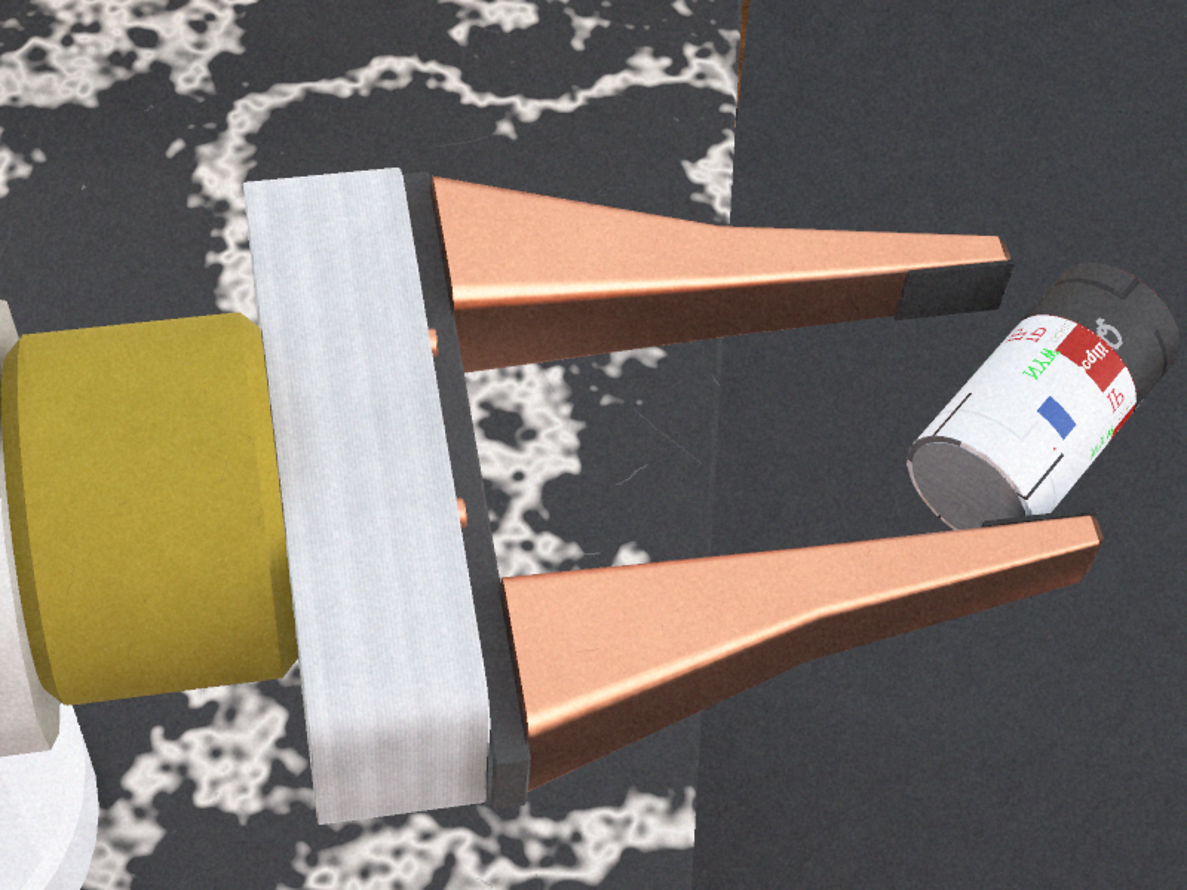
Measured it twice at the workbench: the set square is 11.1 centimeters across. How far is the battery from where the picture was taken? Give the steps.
Actual size ≈ 2.5 cm
Edge pixels: (991, 356), (1099, 451)
Size in the image = √((1099 - 991)² + (451 - 356)²) = 144 px
Focal length ≈ 2300 px
Distance = focal length × actual size / size in the image = 2300 × 2.5 / 144 = 39.9 cm
